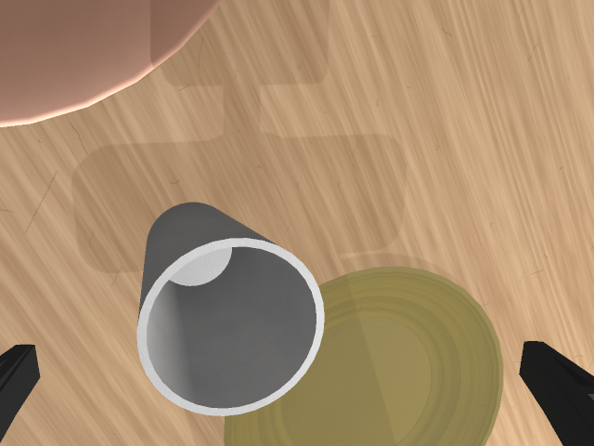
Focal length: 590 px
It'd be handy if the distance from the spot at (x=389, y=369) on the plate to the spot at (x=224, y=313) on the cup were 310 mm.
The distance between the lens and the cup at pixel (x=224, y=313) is 270 mm.
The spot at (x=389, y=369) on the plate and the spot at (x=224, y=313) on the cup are 126 mm apart.
